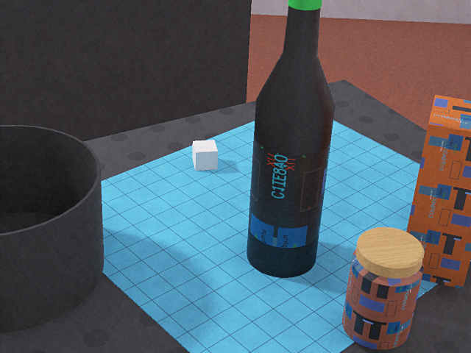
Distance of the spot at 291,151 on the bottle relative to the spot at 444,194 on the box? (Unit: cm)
Around 16 cm.
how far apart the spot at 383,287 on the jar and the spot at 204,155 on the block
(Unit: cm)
Around 35.6 cm.
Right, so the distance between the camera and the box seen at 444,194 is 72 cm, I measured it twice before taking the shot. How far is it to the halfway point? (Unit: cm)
36 cm.
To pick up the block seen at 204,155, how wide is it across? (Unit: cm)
Around 3.1 cm.
